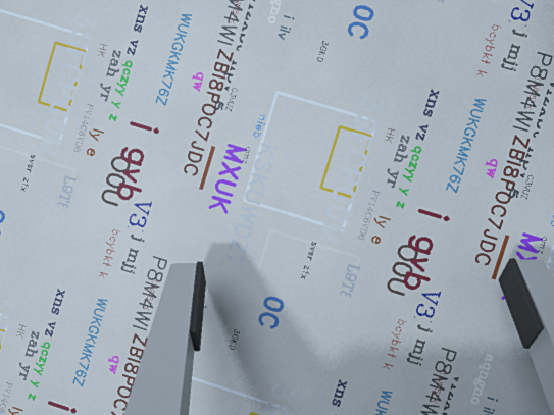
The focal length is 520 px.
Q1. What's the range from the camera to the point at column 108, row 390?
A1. Somewhere near 5.9 in.

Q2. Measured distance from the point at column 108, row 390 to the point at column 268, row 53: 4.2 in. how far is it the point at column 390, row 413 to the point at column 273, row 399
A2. 1.3 in

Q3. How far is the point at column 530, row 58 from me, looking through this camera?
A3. 5.7 in from the camera.

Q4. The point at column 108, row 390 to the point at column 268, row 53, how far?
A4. The stated value is 4.2 in.

